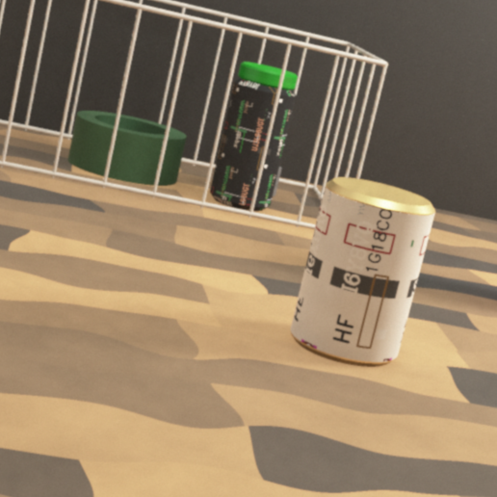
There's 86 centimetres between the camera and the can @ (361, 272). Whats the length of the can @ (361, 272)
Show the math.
Depth = 86.0 cm (as stated)
Edges: (339, 361), (383, 184)
Apparent span = sqrt((383 - 339)^2 + (361 - 184)^2) = 182 px
Focal length: about 1210 px
Actual span = depth * apparent span / focal length = 86.0 * 182 / 1210 = 12.9 cm
